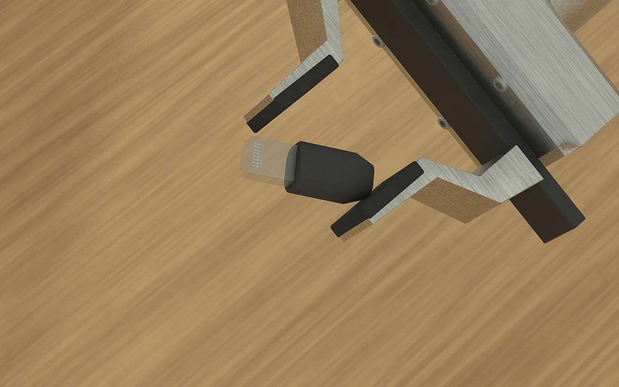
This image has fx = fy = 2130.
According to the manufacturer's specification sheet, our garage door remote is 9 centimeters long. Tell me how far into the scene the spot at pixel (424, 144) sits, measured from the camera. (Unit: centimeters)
78.9 centimeters

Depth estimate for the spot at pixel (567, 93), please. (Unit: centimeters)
65.6 centimeters

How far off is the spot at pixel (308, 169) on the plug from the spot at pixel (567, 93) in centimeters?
8.5 centimeters

